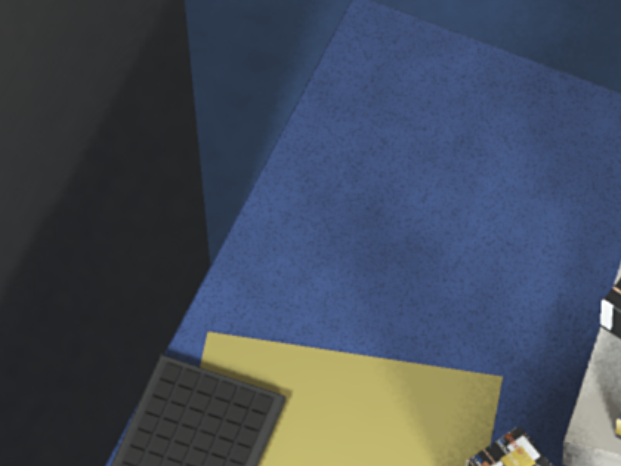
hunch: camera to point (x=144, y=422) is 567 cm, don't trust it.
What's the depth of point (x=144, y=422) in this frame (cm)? 429 cm
